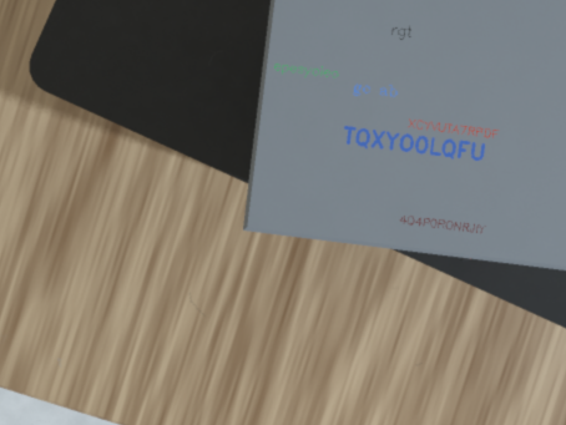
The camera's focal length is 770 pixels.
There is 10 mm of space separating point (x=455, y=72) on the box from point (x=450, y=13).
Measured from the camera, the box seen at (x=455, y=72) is 127 mm away.
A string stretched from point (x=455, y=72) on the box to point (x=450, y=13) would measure 10 mm.
